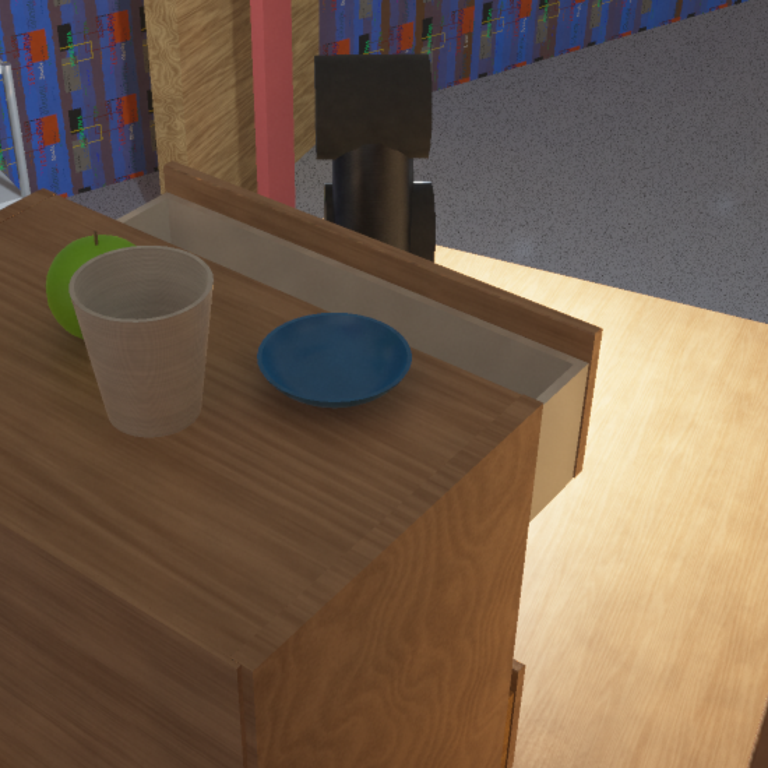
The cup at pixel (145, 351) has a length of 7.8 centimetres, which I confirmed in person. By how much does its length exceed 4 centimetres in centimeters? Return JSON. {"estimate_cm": 3.8}
